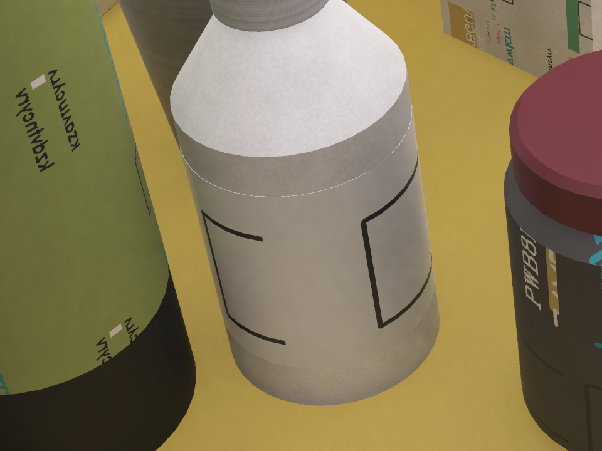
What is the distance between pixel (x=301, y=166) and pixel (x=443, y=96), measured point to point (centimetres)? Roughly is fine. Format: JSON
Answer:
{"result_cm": 17}
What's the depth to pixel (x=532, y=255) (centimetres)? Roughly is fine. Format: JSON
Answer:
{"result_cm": 39}
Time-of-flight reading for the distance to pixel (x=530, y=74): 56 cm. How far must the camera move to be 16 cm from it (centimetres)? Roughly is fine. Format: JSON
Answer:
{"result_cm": 40}
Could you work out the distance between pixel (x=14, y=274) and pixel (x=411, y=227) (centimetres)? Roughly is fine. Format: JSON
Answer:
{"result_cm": 11}
